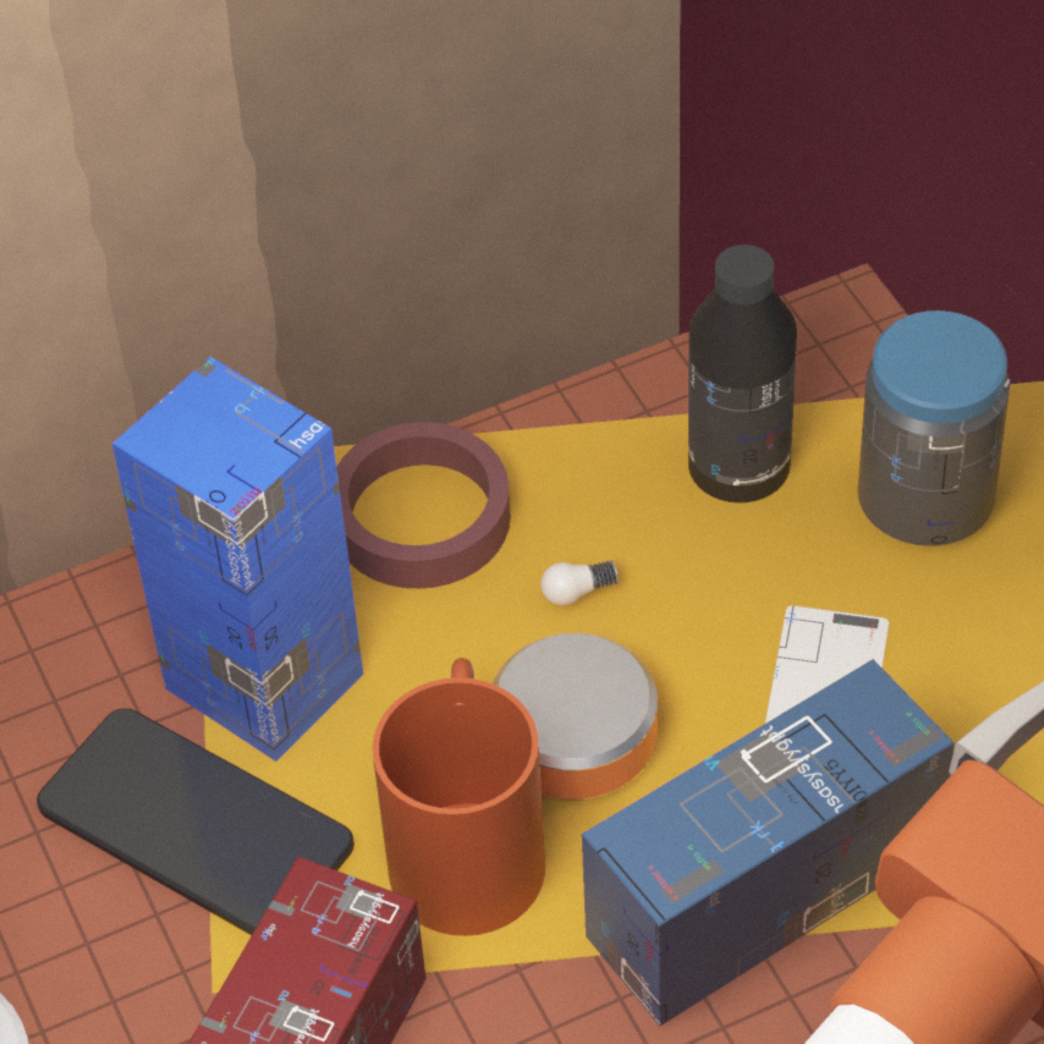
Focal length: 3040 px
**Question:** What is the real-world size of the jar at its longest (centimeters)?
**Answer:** 13 cm

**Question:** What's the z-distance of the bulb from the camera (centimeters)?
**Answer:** 160 cm

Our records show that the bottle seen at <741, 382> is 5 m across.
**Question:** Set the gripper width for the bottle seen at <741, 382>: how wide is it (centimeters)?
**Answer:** It looks closer to 5 cm, so I'd double-check that 5 m.

